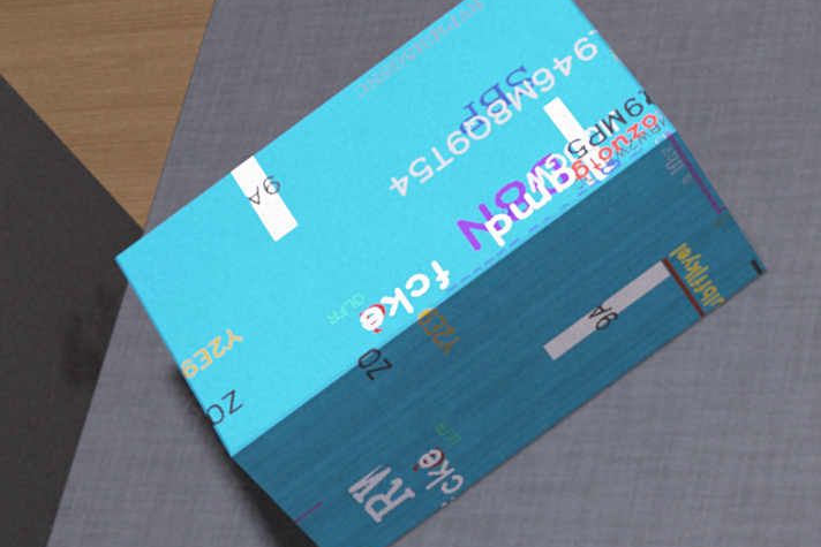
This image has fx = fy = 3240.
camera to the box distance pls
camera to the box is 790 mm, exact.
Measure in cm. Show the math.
Distance = 79.0 cm, as given
There's nothing to calculate: the depth is 79.0 cm.
